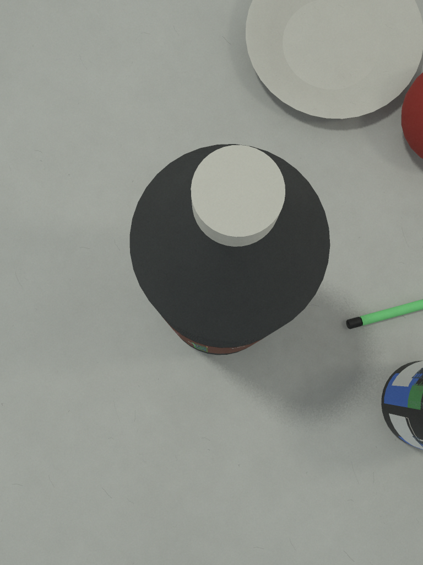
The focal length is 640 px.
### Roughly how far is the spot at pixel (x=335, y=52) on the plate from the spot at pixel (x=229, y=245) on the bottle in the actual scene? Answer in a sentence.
Taking depth into account, the spot at pixel (x=335, y=52) on the plate and the spot at pixel (x=229, y=245) on the bottle are 0.379 m apart.

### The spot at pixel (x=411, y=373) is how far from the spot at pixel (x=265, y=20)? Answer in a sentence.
The straight-line distance between the spot at pixel (x=265, y=20) and the spot at pixel (x=411, y=373) is 0.306 m.

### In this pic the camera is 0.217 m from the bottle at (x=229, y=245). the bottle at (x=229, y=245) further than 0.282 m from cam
No.

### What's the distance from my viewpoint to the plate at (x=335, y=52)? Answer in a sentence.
The distance from the camera to the plate at (x=335, y=52) is 0.536 m.

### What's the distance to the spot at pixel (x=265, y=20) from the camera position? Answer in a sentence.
The distance from the camera to the spot at pixel (x=265, y=20) is 0.53 m.

